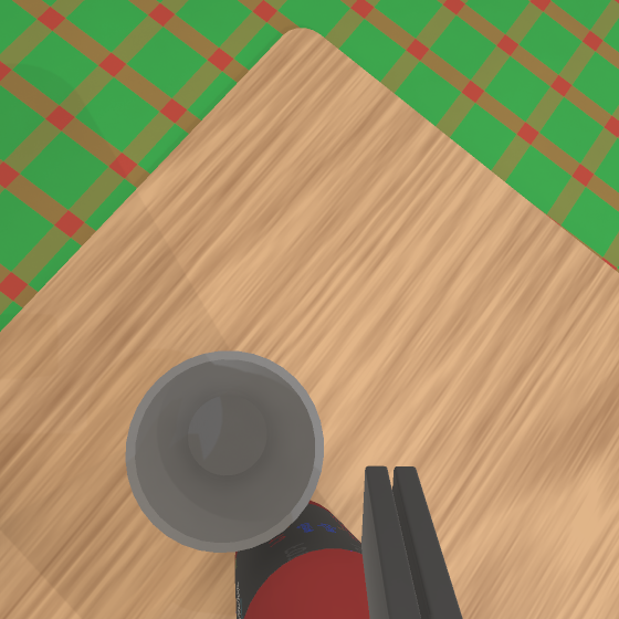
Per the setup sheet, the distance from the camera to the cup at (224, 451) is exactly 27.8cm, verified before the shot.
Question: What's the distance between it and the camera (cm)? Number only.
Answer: 27.8

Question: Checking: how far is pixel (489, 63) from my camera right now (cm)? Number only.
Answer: 34.9

